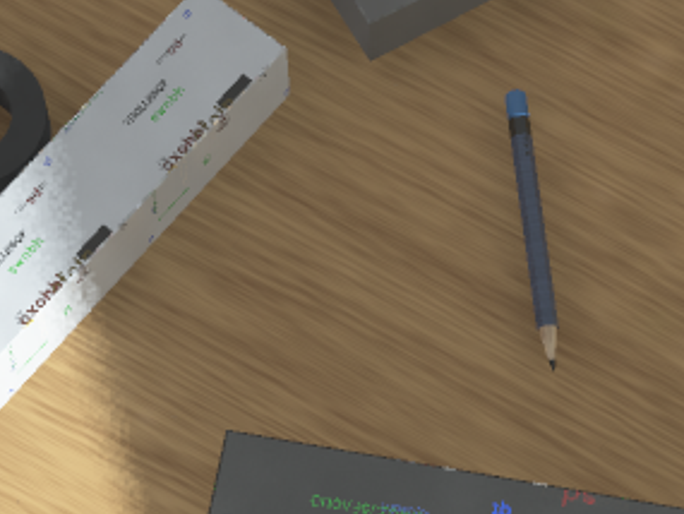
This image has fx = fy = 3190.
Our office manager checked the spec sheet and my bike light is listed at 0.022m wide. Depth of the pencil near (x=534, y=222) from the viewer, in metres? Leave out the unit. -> 1.149
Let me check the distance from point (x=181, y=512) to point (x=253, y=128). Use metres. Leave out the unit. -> 0.149
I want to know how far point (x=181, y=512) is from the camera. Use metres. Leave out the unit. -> 1.114
